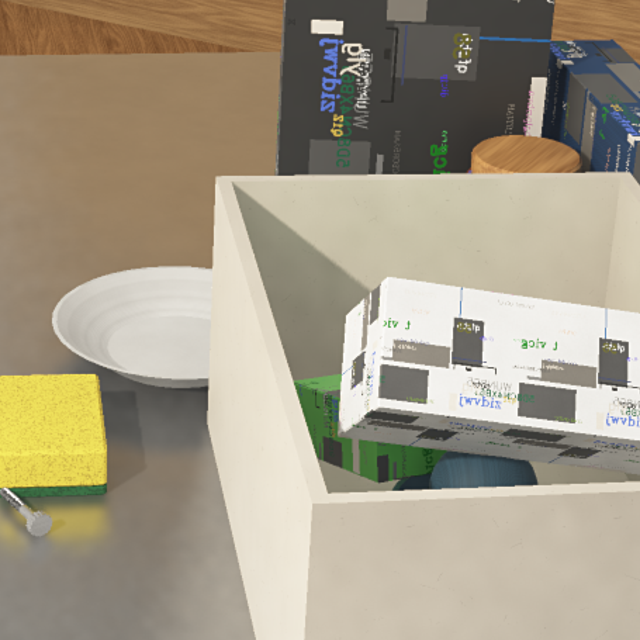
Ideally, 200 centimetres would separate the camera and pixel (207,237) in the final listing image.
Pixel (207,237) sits 161.8 centimetres from the camera.
